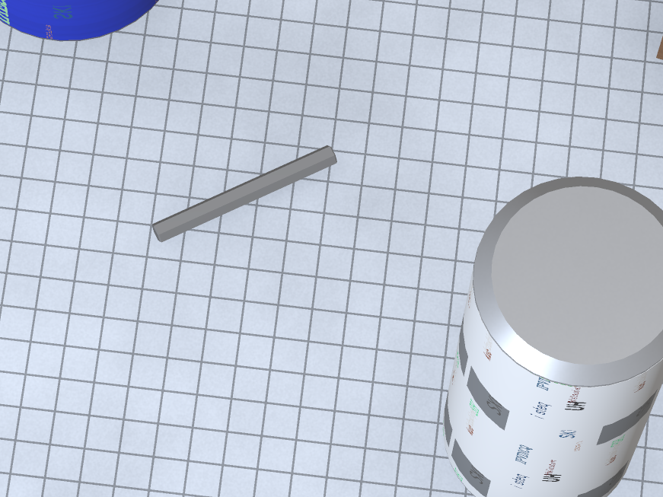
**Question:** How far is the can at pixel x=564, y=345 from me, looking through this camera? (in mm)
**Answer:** 772 mm.

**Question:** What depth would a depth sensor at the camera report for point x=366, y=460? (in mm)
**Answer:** 901 mm.

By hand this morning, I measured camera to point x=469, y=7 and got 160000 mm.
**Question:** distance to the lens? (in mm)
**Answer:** It looks closer to 947 mm, so I'd double-check that 160000 mm.

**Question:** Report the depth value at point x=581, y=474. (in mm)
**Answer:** 850 mm.

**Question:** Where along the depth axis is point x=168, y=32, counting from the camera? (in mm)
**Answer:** 942 mm.

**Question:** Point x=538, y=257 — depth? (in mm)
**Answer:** 780 mm.

